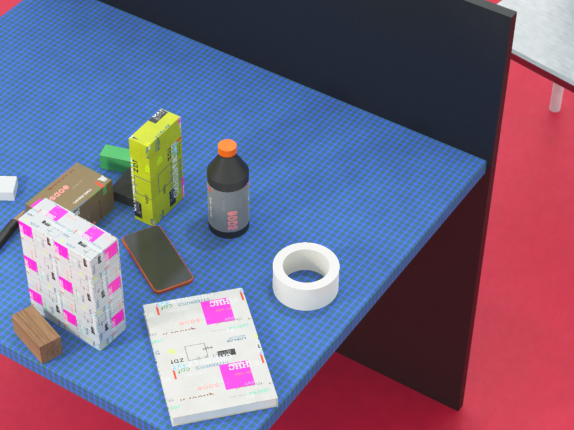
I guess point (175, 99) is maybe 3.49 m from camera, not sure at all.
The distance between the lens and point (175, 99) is 2.84 m.
